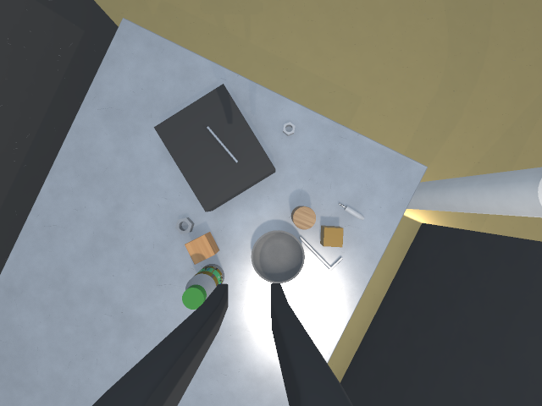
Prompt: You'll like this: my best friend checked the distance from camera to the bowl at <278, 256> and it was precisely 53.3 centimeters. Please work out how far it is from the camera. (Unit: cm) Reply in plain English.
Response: The bowl at <278, 256> has a depth from the camera of 53.3 centimetres.

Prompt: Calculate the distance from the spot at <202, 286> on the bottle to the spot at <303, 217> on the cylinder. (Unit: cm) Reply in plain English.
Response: Between the spot at <202, 286> on the bottle and the spot at <303, 217> on the cylinder, the distance is 21 centimetres.

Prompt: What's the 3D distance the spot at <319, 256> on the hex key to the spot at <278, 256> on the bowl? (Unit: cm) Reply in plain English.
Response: The spot at <319, 256> on the hex key and the spot at <278, 256> on the bowl are 8.4 centimetres apart.

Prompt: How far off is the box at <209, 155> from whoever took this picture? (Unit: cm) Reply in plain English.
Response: The box at <209, 155> is at a depth of 48.6 centimetres.

